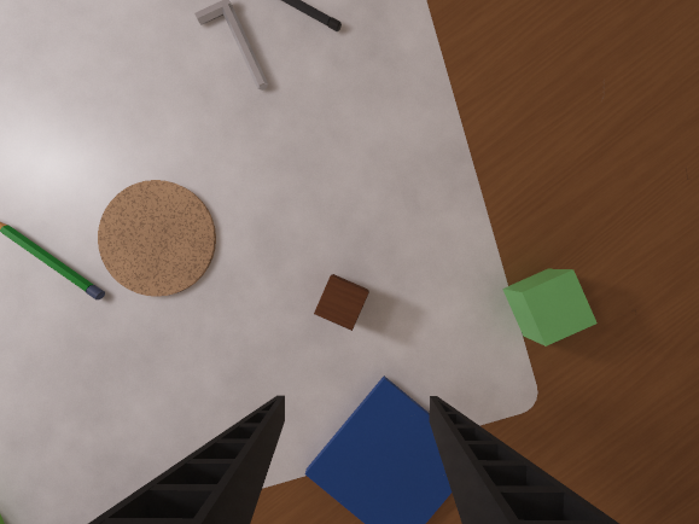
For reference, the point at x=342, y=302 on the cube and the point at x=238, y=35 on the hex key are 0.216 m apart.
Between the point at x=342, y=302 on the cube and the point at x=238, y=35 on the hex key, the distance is 0.216 m.
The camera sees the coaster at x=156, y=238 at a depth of 0.291 m.
